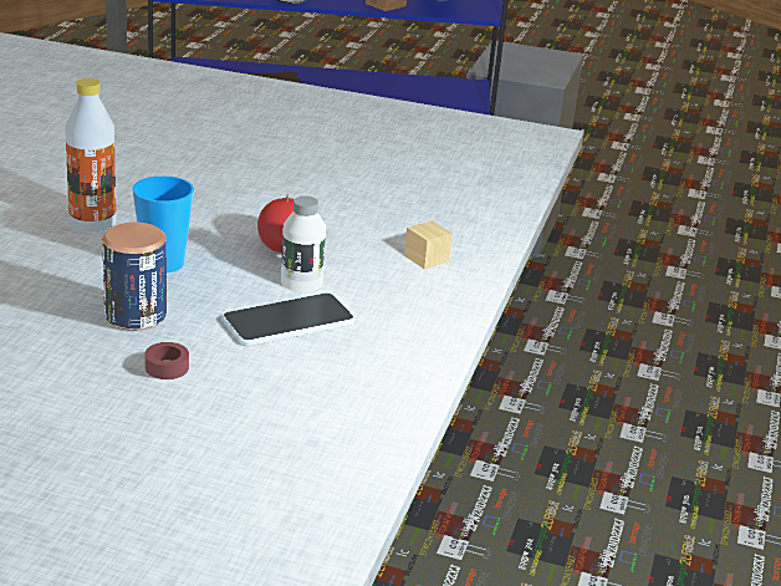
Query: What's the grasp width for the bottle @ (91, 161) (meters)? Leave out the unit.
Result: 0.06
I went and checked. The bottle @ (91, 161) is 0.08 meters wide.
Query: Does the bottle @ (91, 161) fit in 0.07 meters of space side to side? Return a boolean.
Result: false
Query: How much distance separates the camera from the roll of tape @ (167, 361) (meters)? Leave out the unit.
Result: 1.98
